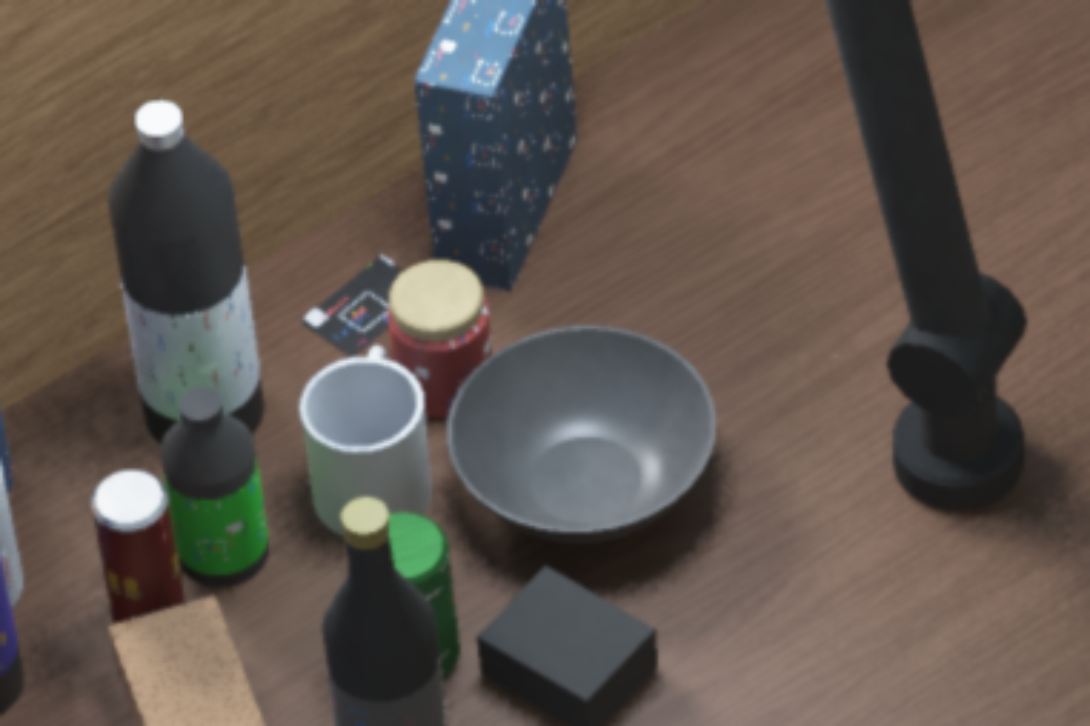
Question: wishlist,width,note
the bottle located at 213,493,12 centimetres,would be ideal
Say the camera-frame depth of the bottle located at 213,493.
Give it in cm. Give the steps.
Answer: True size ≈ 6.4 cm
Opposite edges: (169, 494), (259, 480)
Size in the image = √((259 - 169)² + (494 - 480)²) = 91 px
Focal length ≈ 6330 px
Depth = focal length · true size / size in the image = 6330 · 6.4 / 91 = 445.2 cm
